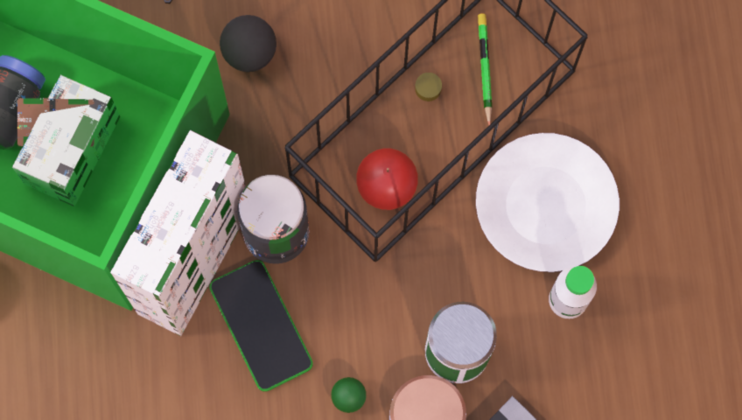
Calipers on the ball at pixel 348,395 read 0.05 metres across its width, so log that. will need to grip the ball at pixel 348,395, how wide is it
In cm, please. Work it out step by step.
True span ≈ 5.0 cm (from the question)
So the width is 5.0 cm.
